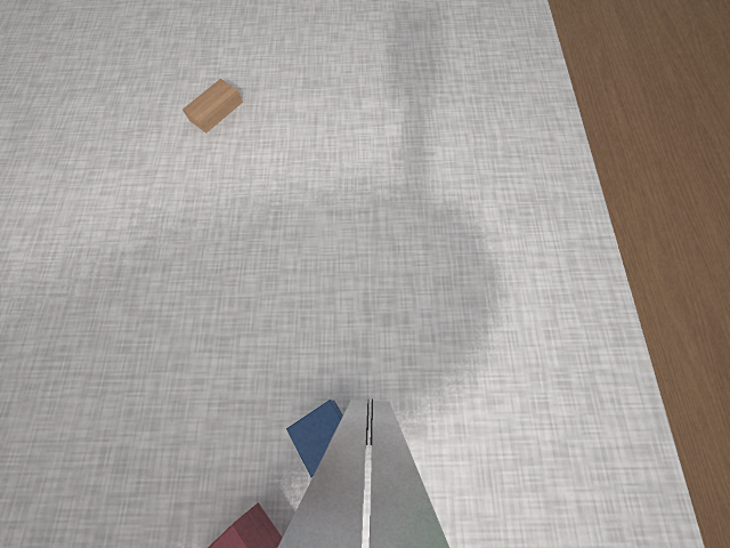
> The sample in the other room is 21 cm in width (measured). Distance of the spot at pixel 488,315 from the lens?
31.3 cm
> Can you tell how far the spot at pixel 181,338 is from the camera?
31.2 cm
